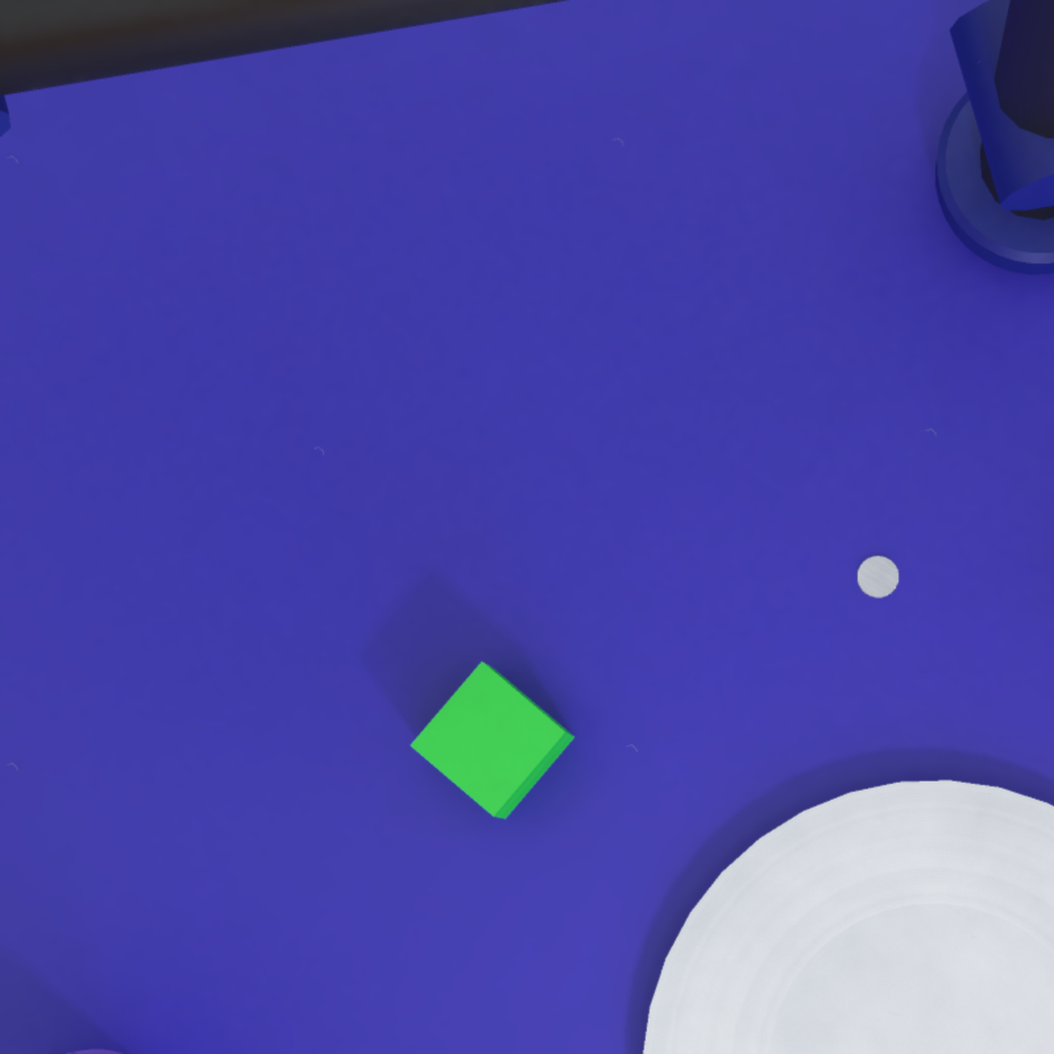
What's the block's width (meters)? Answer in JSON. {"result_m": 0.05}
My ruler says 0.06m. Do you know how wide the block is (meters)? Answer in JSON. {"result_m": 0.06}
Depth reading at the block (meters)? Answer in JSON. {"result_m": 1.59}
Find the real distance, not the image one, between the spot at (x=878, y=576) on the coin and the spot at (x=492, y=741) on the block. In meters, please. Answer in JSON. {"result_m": 0.22}
